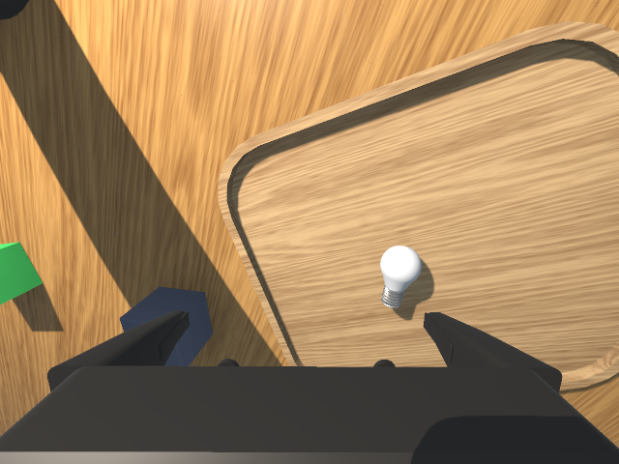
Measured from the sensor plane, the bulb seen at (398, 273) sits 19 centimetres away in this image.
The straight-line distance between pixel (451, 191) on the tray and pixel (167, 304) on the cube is 25 centimetres.
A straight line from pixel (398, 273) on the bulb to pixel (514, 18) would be 15 centimetres long.
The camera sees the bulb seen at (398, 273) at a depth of 19 centimetres.
